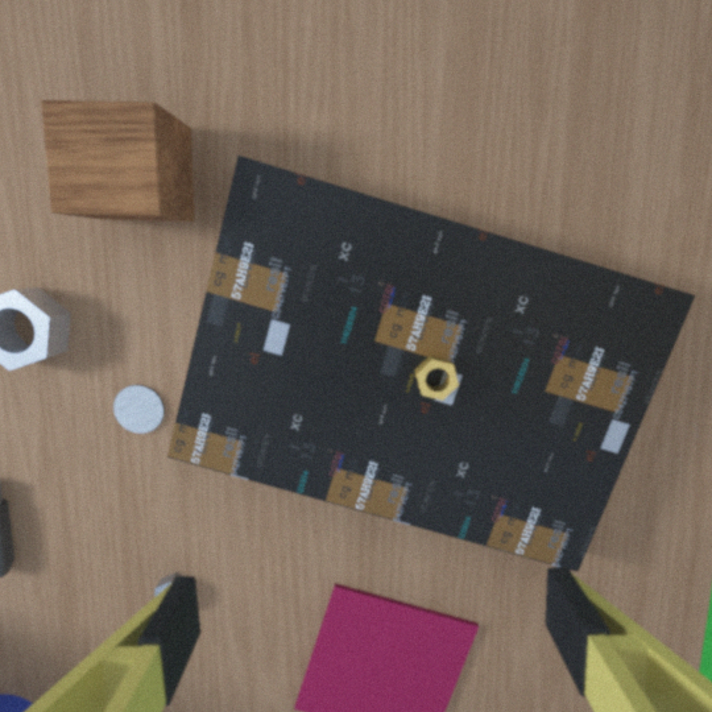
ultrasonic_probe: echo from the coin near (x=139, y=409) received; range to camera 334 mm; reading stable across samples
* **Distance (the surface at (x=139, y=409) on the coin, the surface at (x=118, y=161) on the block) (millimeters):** 155
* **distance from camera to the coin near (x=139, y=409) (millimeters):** 334
